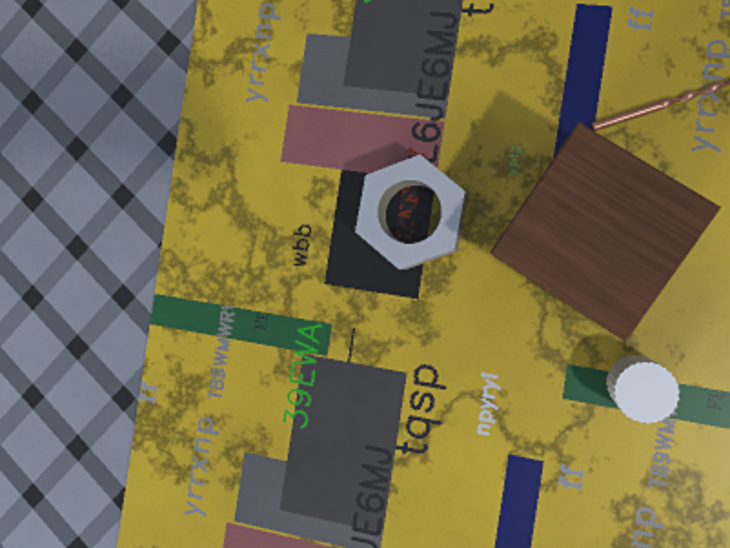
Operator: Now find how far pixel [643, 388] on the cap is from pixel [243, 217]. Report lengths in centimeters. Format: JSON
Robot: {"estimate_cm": 17}
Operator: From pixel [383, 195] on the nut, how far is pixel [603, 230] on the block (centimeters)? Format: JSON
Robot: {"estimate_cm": 8.6}
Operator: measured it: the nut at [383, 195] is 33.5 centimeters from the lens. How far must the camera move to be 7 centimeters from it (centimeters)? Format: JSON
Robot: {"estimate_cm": 26.5}
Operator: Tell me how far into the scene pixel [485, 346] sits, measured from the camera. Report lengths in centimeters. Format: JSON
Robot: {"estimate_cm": 34.7}
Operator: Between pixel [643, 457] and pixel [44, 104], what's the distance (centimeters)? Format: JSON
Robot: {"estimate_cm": 29.3}
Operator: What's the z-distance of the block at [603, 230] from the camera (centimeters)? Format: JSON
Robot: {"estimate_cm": 28.9}
